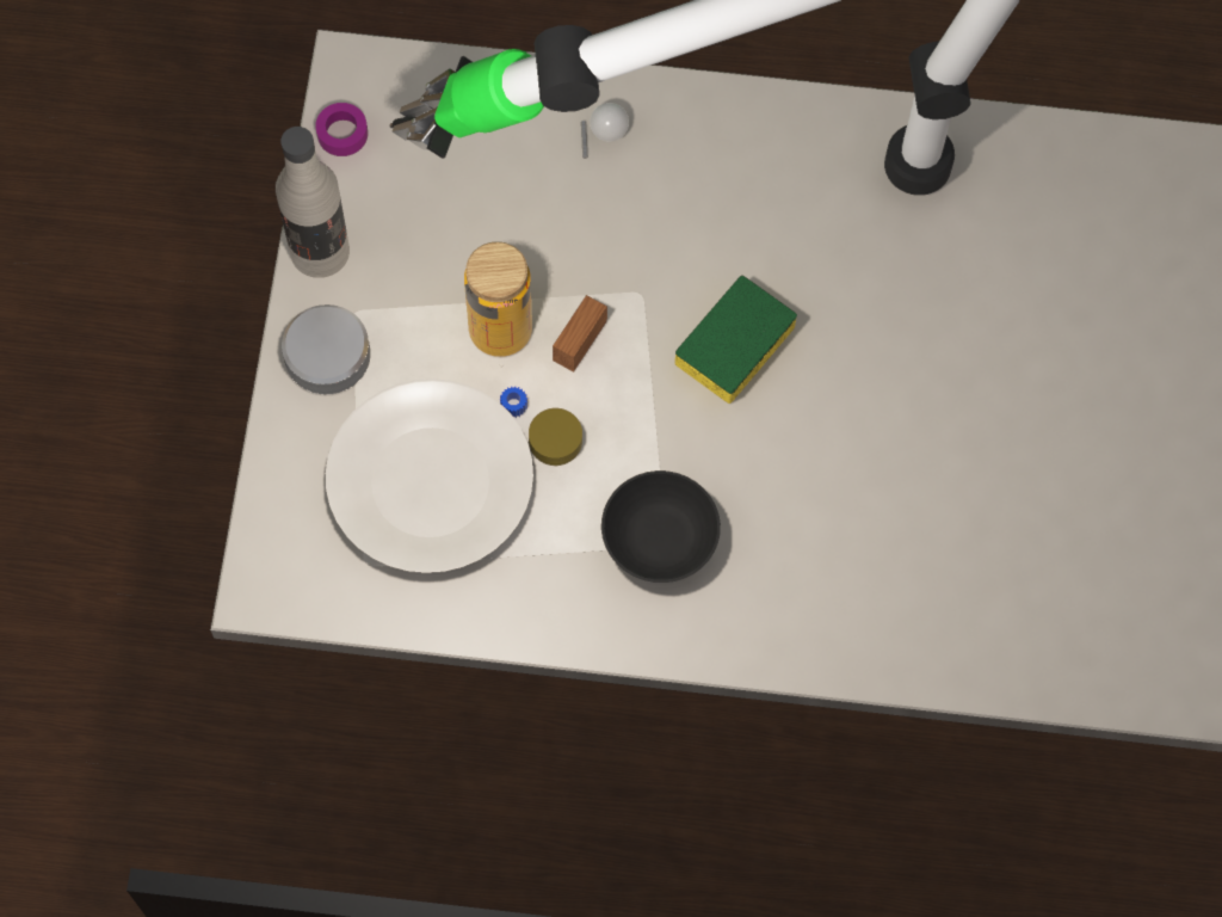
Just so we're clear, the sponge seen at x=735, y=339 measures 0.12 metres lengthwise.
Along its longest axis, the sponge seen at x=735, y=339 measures 0.12 metres.
